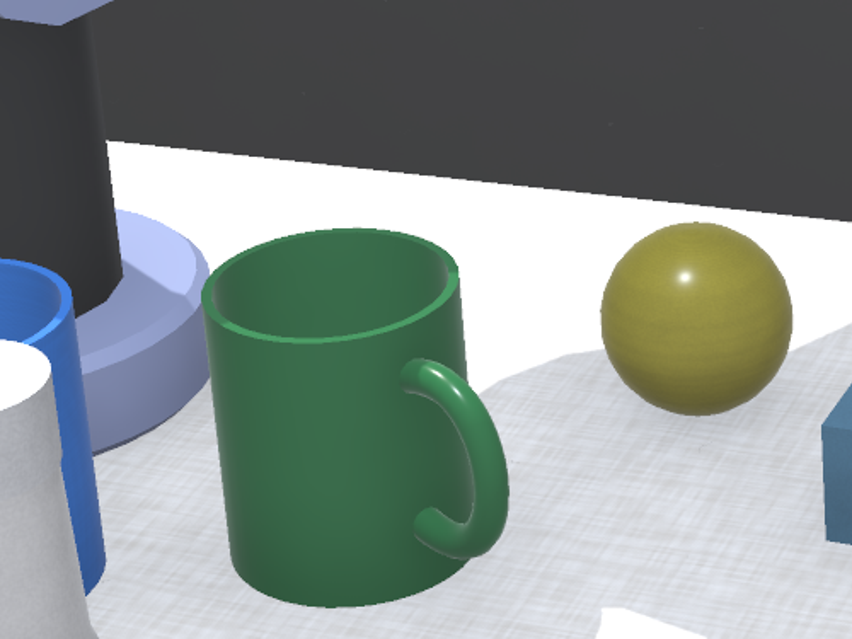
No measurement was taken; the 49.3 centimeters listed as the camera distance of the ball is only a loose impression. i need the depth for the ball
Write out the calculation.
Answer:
True span ~ 5.9 cm
Edge pixels: (628, 250), (764, 387)
Apparent span = sqrt((764 - 628)**2 + (387 - 250)**2) = 193 px
Focal length ~ 3280 px
Distance from the camera = focal length * true span / apparent span = 3280 * 5.9 / 193 = 100.3 cm
